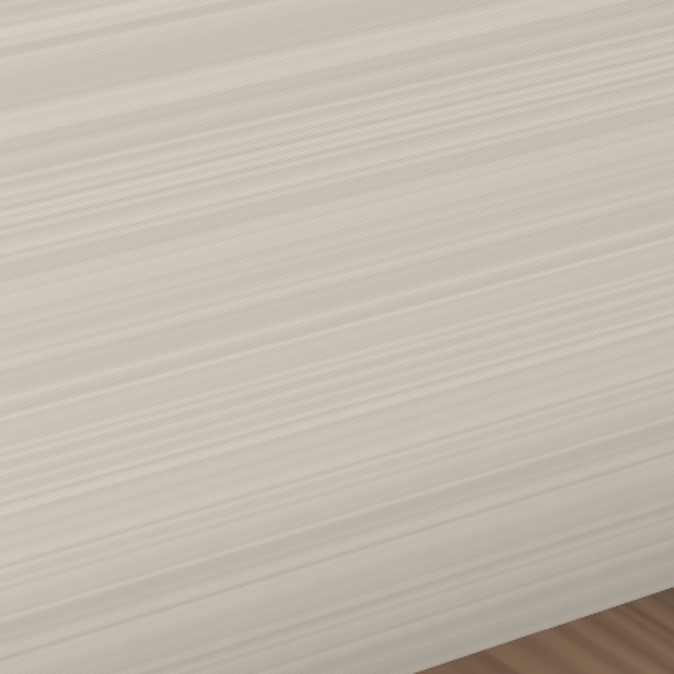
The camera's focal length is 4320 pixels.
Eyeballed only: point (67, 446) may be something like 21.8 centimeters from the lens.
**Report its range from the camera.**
It's about 47.1 centimeters away.

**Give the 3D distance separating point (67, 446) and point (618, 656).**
Close to 8.8 centimeters.

